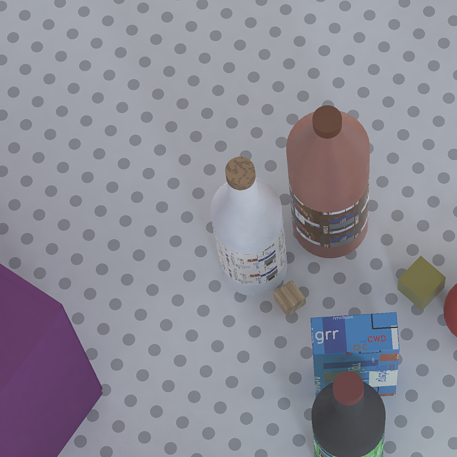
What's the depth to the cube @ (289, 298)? 216 centimetres.
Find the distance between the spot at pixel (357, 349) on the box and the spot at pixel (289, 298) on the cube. 21 centimetres.
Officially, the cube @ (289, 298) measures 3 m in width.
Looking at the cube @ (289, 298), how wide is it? 3 m can't be right. It looks like about 3 centimetres.
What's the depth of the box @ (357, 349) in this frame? 197 centimetres.
